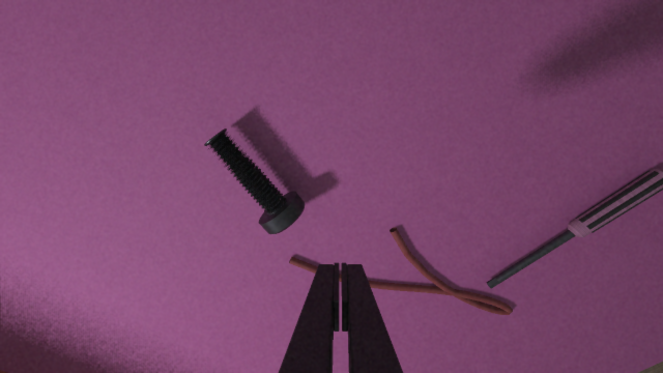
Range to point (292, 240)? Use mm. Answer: 255 mm.
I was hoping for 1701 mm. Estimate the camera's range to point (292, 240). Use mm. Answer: 255 mm or so.
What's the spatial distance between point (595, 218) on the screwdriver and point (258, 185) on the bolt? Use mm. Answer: 266 mm or so.
